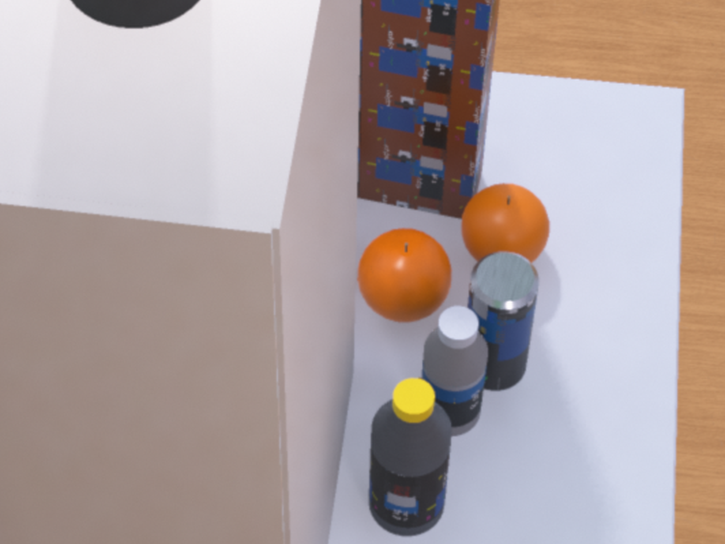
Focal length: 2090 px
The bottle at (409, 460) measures 0.06 m across.
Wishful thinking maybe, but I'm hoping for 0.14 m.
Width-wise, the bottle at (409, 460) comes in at 0.06 m.
